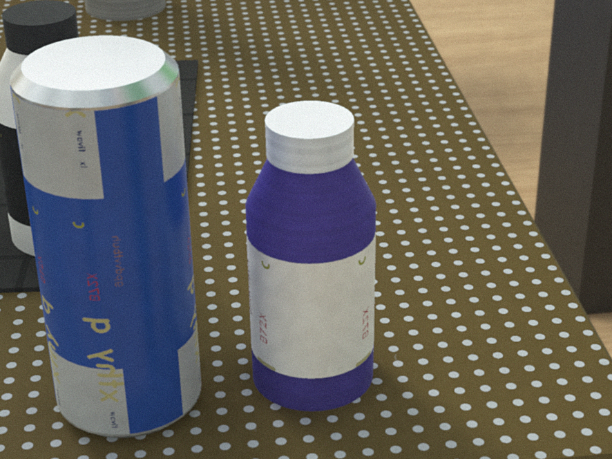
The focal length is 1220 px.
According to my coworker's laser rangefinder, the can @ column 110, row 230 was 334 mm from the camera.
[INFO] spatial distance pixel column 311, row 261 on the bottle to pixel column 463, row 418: 73 mm
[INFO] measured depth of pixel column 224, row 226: 486 mm
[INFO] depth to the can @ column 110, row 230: 334 mm
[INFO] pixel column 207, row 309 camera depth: 435 mm
